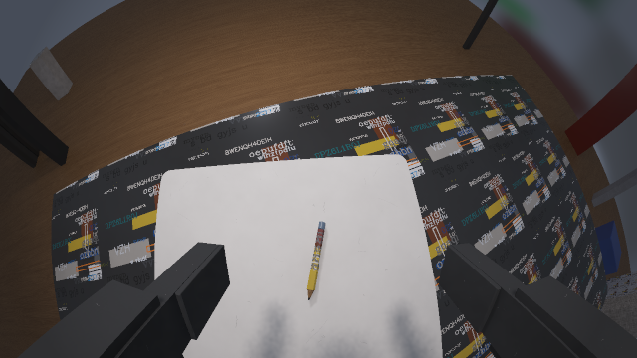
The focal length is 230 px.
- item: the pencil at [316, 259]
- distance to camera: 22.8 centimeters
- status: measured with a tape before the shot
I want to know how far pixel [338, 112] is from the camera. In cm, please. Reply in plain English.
31.9 centimeters from the camera.
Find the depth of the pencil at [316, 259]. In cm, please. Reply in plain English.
It's 22.8 centimeters.
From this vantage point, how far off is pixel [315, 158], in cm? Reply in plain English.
Depth: 28.4 centimeters.
